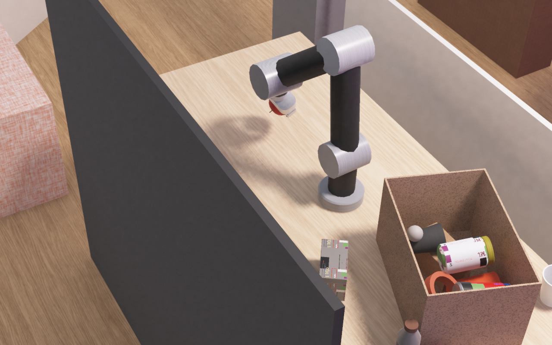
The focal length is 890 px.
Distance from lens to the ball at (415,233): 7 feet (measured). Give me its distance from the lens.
7 feet
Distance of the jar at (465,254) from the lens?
6.8 feet
